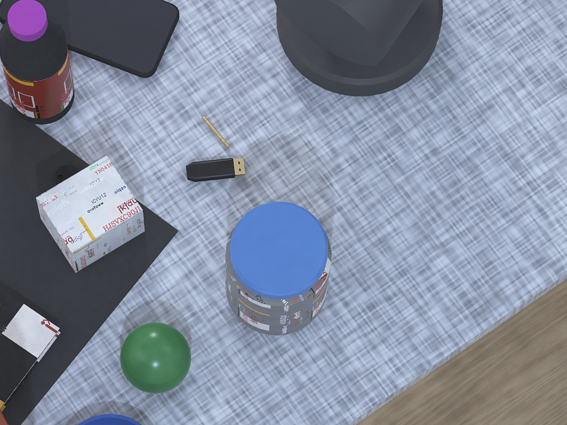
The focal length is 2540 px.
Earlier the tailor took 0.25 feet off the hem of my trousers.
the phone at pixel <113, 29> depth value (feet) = 7
